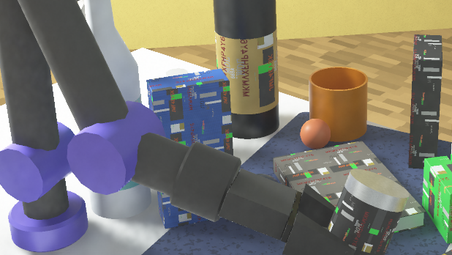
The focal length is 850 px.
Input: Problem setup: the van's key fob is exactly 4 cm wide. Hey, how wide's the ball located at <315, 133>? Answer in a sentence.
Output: That'd be about 4.1 cm.
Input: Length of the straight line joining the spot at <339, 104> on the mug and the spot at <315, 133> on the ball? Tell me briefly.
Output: Looks like 5.6 cm.
